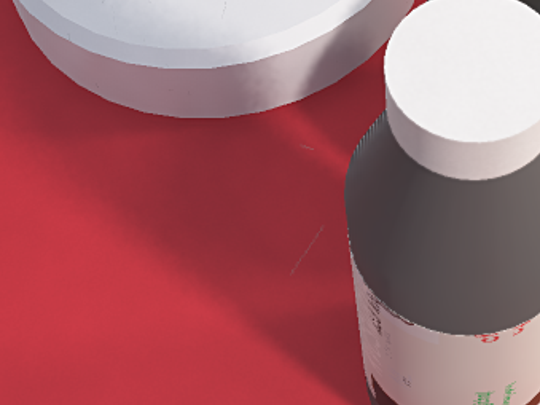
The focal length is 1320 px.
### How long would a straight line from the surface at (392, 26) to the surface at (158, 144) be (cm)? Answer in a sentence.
I'd say 7.8 centimetres.

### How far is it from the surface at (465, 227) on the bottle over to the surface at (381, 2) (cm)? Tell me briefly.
Just about 15.6 centimetres.

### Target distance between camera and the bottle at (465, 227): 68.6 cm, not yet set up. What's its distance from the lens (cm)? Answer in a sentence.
I'd say 23.4 centimetres.

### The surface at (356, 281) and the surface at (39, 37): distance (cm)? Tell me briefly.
roughly 15.8 centimetres

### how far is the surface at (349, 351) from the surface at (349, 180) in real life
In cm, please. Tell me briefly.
roughly 10.8 centimetres

